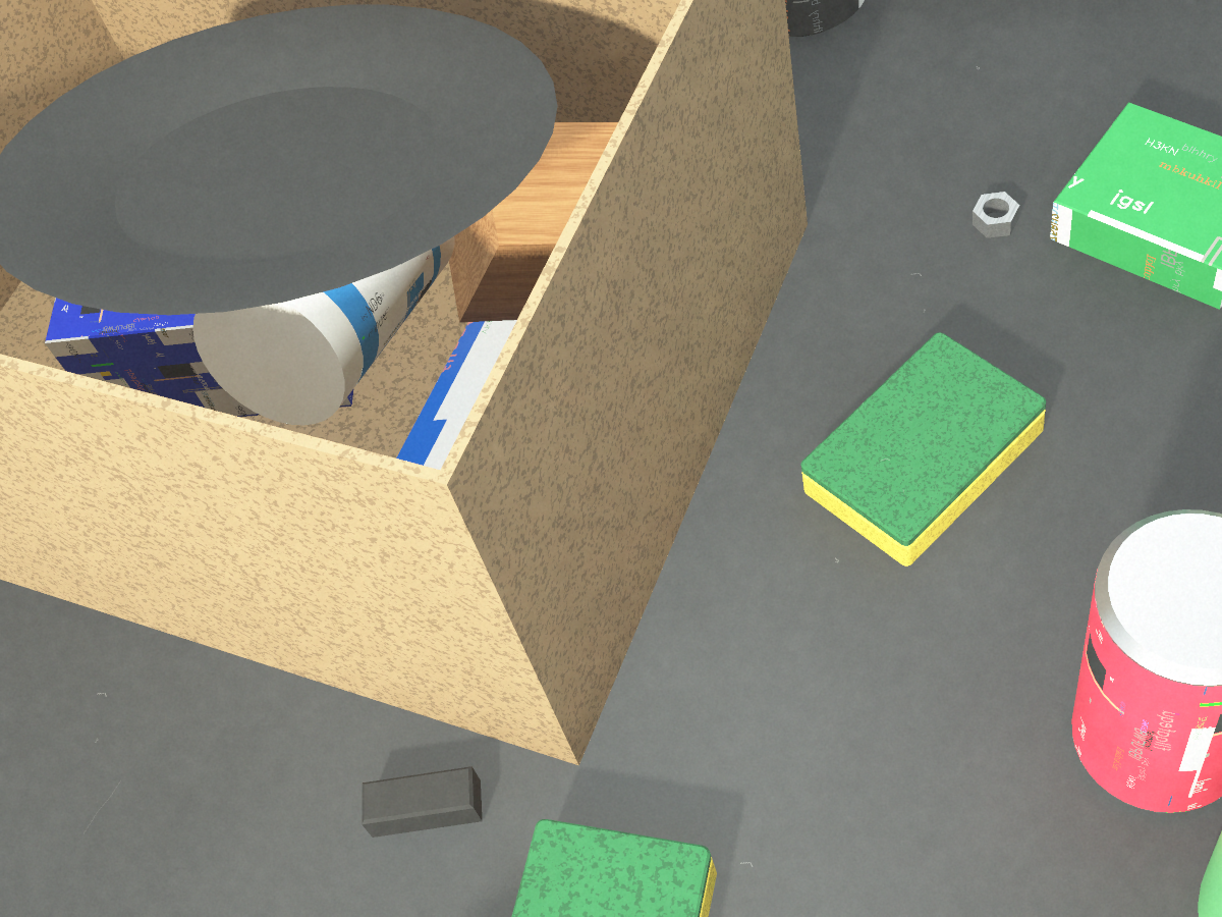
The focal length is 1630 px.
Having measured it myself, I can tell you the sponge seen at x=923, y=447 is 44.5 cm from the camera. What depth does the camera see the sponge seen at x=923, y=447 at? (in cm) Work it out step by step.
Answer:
Depth ≈ 44.5 cm (given)
No estimate is needed, so the answer is 44.5 cm.
